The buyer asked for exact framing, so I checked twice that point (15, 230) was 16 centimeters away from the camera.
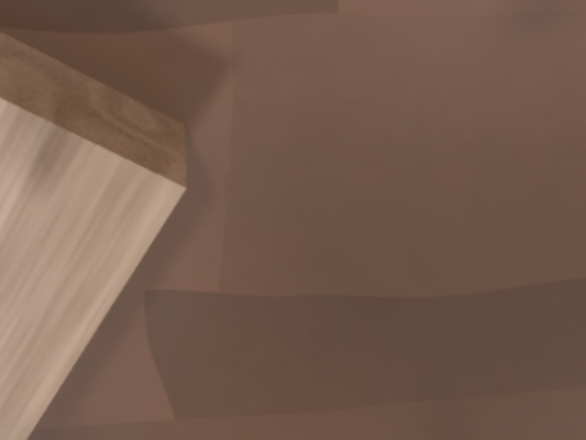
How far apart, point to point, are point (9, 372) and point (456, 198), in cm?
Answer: Straight-line distance, point (9, 372) to point (456, 198): 9.2 centimeters.
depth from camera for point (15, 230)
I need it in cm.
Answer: Relative to the camera, point (15, 230) sits at a depth of 16 centimeters.
